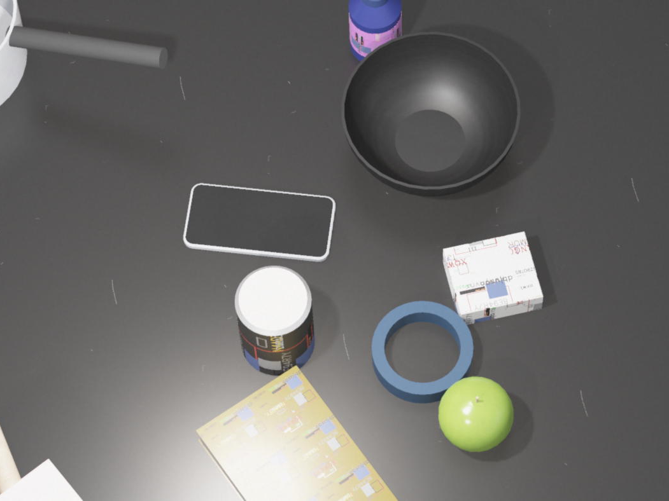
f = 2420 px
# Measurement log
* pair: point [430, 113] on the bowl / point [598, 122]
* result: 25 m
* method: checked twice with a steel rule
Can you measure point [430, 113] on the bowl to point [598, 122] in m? That 25 m doesn't fit this picture. I'd estimate 0.18 m.
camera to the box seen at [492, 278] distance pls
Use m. The box seen at [492, 278] sits about 2.42 m away.
